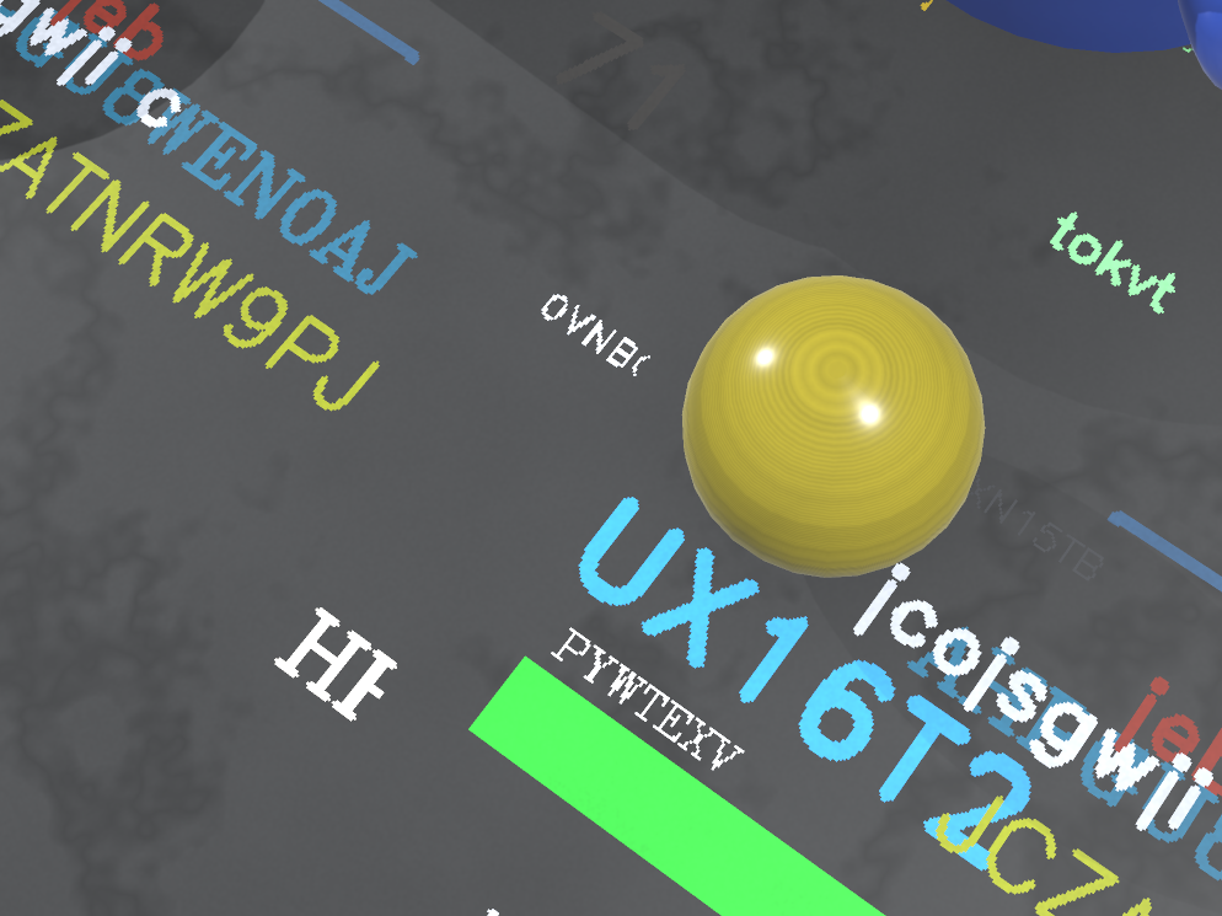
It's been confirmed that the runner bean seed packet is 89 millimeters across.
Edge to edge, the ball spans 38 millimeters.
